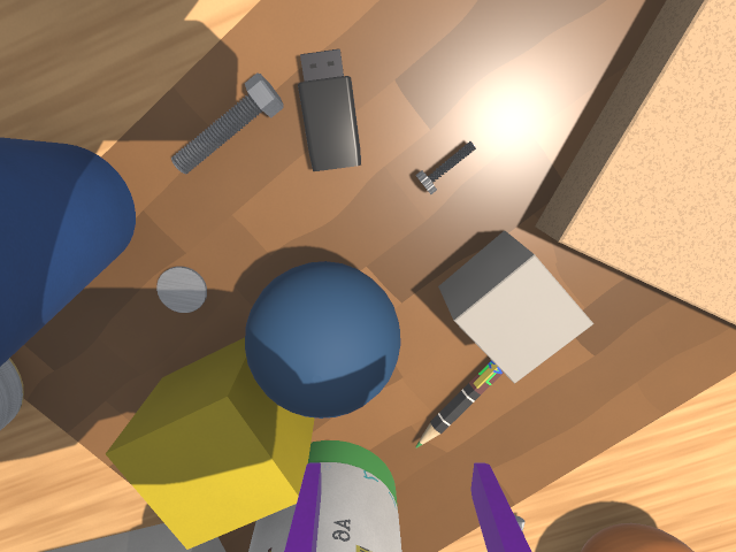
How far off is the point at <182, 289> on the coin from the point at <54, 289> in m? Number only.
0.068

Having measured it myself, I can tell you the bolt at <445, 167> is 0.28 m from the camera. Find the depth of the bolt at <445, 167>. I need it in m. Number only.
0.28

